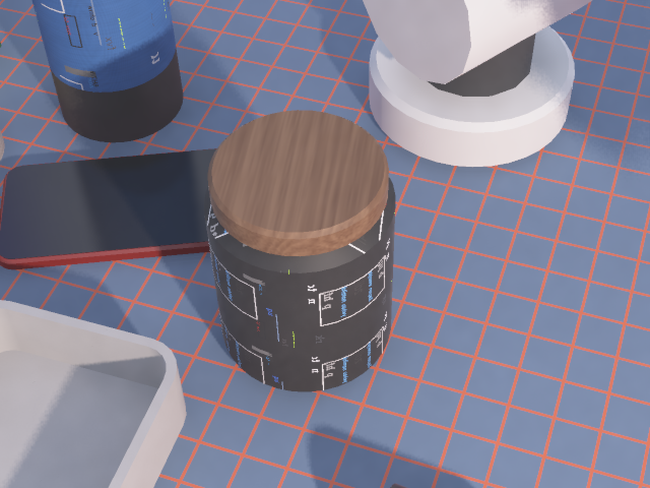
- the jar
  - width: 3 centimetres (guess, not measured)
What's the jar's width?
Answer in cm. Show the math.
Distance: about 50.7 cm
Opposite edges: (210, 247), (393, 254)
Apparent span = sqrt((393 - 210)^2 + (254 - 247)^2) = 183 px
Focal length: about 1120 px
Physical span = distance * apparent span / focal length = 50.7 * 183 / 1120 = 8.3 cm
